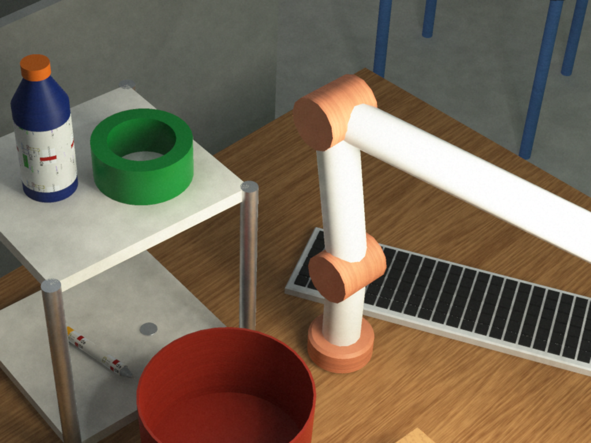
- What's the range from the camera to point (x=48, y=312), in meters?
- 1.25 meters
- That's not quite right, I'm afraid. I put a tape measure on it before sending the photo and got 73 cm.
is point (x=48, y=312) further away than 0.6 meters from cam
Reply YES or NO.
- YES
